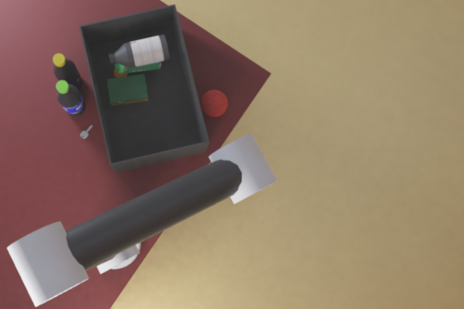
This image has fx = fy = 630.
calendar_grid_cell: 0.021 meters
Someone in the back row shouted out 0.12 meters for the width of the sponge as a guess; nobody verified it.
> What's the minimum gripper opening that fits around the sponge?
Approx. 0.07 meters
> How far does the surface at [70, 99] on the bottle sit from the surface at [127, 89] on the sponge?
Approx. 0.19 meters
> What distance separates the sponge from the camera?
Approx. 1.75 meters
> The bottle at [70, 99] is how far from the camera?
Approx. 1.63 meters
